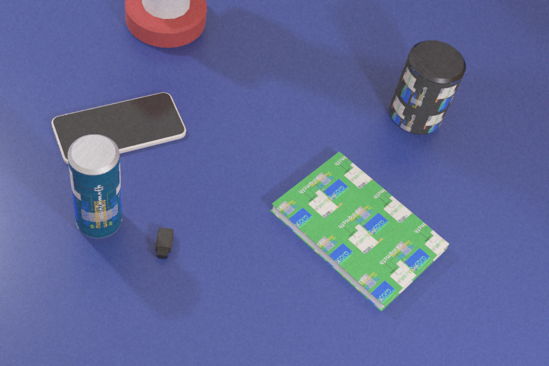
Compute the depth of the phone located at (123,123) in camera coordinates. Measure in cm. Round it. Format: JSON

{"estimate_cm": 104}

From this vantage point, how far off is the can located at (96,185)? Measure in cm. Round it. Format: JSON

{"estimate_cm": 86}

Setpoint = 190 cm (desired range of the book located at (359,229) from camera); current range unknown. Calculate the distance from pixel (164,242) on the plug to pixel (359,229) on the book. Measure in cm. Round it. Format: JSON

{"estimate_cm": 23}

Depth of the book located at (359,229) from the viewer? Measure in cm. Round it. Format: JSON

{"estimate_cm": 98}

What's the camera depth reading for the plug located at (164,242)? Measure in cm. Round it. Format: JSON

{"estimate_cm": 94}

